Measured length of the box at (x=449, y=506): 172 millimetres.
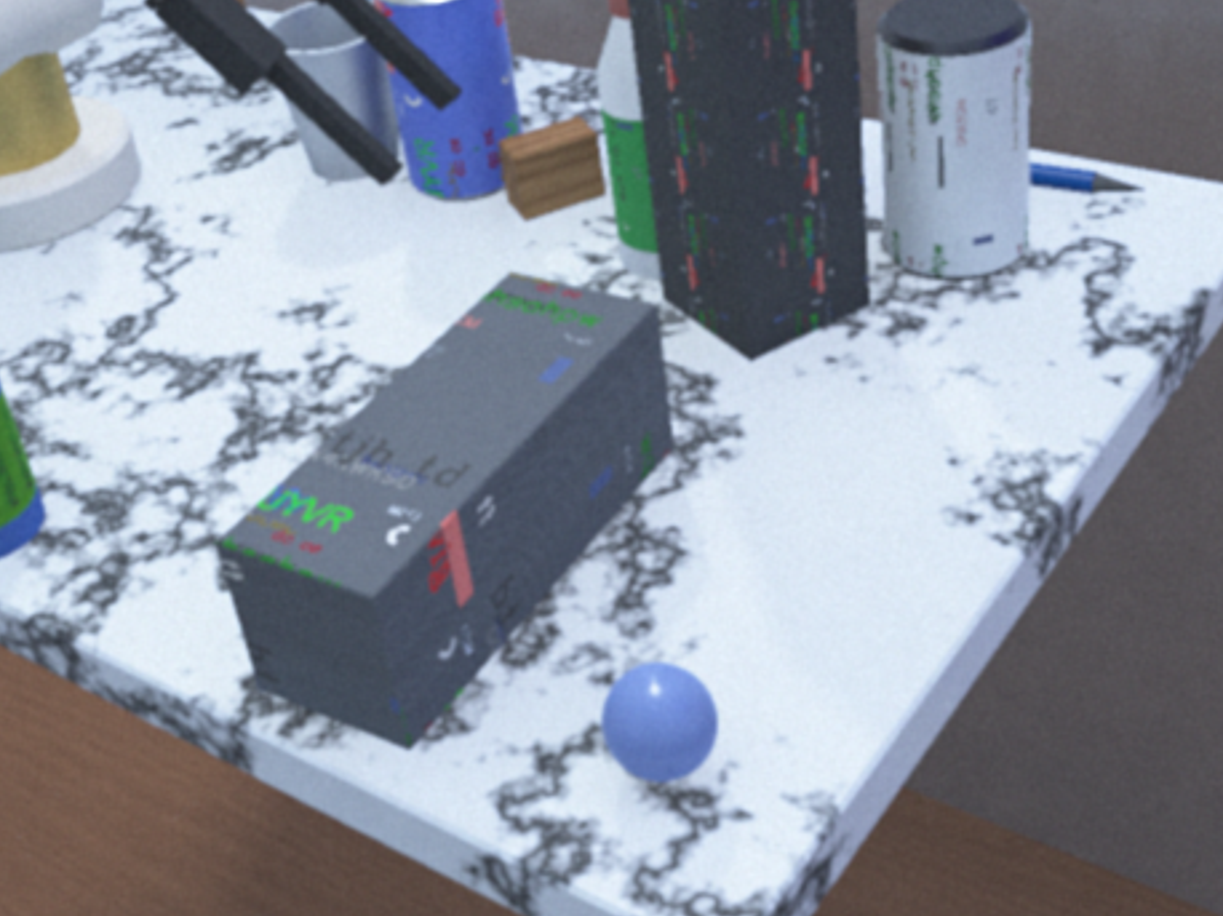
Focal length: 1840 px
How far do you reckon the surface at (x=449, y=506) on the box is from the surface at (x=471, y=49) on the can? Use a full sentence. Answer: From the surface at (x=449, y=506) on the box to the surface at (x=471, y=49) on the can it is 294 millimetres.
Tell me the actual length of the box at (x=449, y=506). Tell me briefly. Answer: Along its longest axis, the box at (x=449, y=506) measures 172 millimetres.
